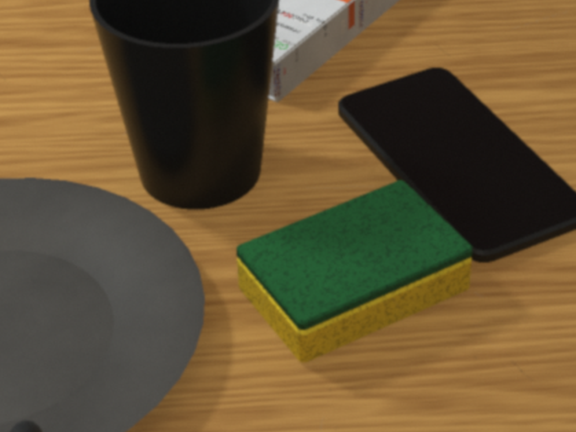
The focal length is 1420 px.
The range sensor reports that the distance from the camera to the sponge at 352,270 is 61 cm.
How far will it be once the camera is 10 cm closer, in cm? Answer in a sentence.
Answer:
That comes to 51 cm.
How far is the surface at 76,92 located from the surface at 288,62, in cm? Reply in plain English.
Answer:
Straight-line distance, the surface at 76,92 to the surface at 288,62: 11.5 cm.
